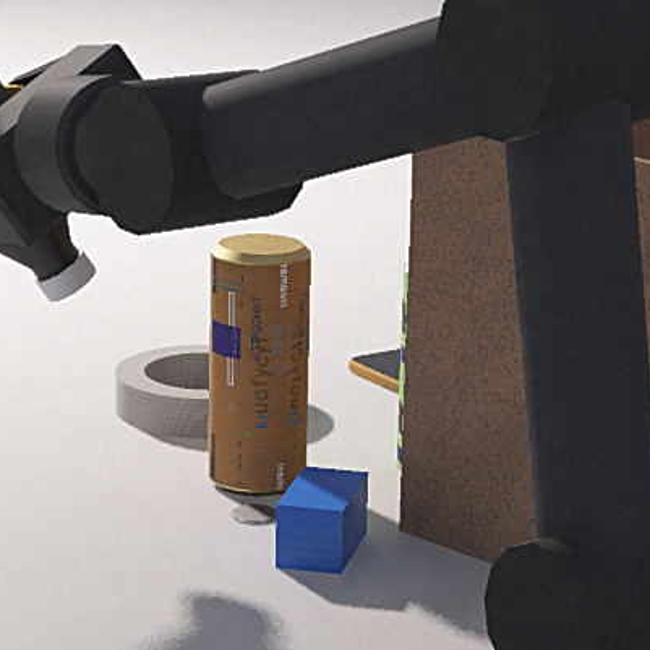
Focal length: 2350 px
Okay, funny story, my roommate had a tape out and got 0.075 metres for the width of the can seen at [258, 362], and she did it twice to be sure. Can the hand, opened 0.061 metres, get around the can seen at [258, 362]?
no
